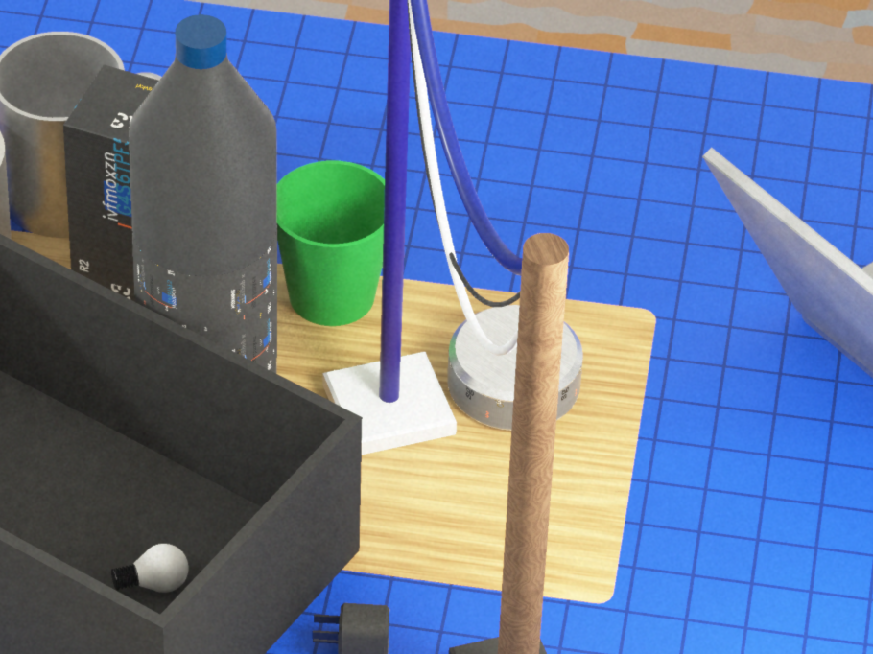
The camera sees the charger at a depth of 7.7 ft.
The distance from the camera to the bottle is 7.7 ft.
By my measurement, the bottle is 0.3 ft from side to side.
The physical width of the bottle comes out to 0.3 ft.
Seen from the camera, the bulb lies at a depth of 8.3 ft.
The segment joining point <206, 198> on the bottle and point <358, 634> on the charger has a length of 0.9 ft.
